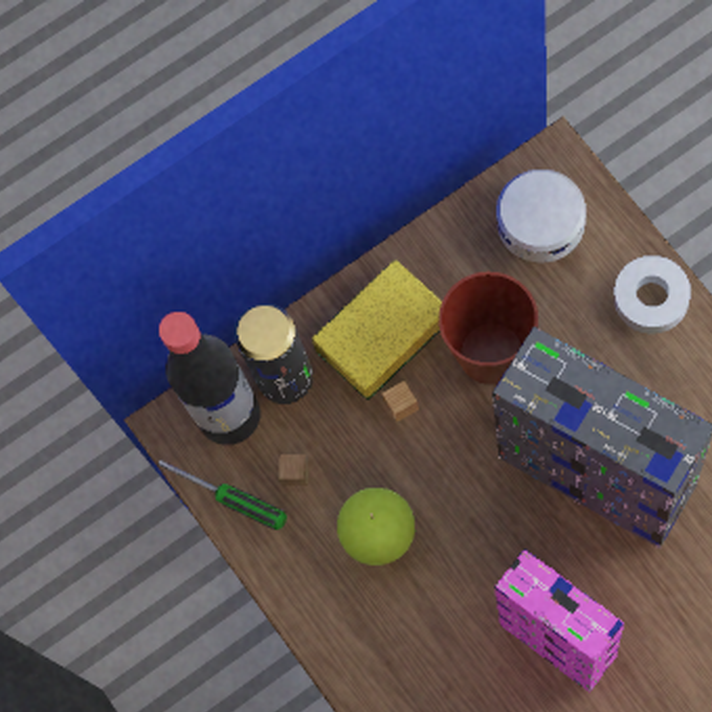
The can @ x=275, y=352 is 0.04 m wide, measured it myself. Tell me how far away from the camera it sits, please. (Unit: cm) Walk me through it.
Physical span: about 4.0 cm (as stated)
Edge pixels: (250, 366), (300, 341)
Apparent span = sqrt((300 - 250)^2 + (366 - 341)^2) = 56 px
Focal length: about 1720 px
Depth = focal length * physical span / apparent span = 1720 * 4.0 / 56 = 122.9 cm
